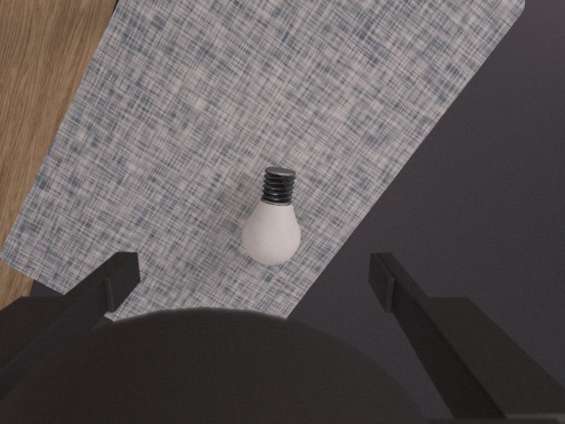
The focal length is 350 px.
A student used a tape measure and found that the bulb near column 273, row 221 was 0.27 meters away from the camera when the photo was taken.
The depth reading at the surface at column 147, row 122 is 0.289 meters.
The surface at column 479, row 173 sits 0.305 meters from the camera.
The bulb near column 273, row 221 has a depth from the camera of 0.27 meters.
